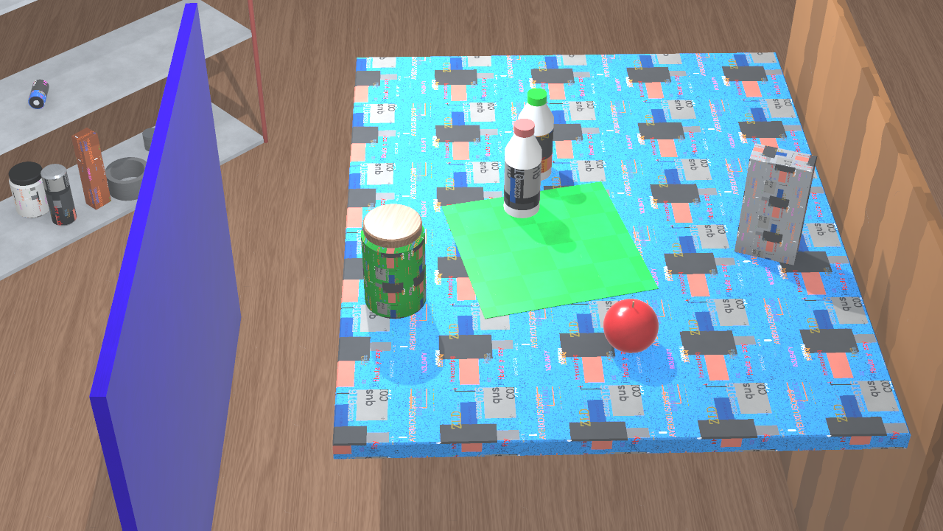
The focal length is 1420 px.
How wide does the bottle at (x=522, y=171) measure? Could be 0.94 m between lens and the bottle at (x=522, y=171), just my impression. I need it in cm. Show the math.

Distance from the camera ≈ 207.1 cm
Edges: (505, 168), (541, 168)
Span in the image = 541 - 505 = 36 px
Physical span = distance from the camera · span in the image / focal length = 207.1 · 36 / 1420 = 5.3 cm
